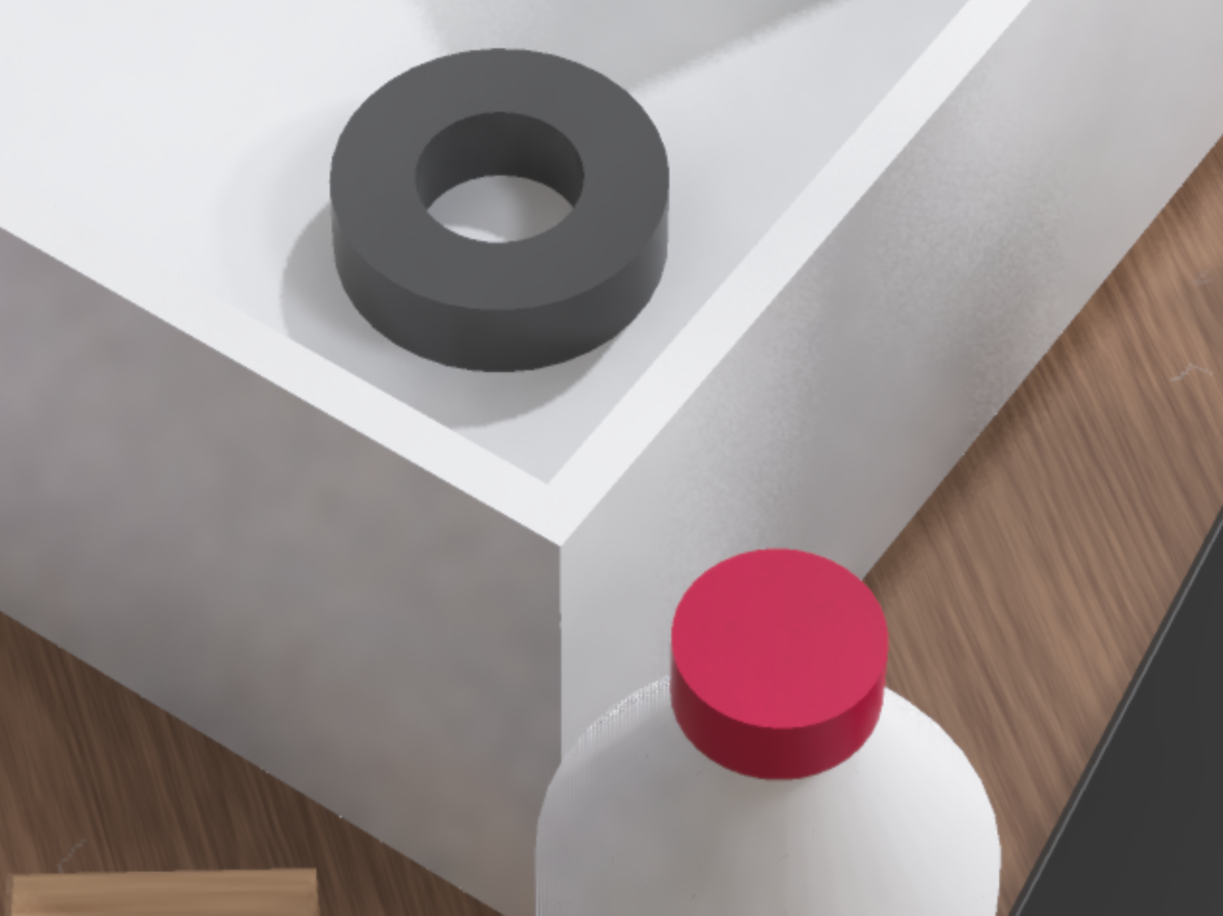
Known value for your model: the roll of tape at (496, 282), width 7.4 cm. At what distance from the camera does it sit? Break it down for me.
Physical span ≈ 7.4 cm (your figure)
Edge pixels: (332, 210), (668, 210)
Span in pixels = 668 − 332 = 336 px
Focal length ≈ 5070 px
Distance from the camera = focal length × physical span / span in pixels = 5070 × 7.4 / 336 = 111.7 cm
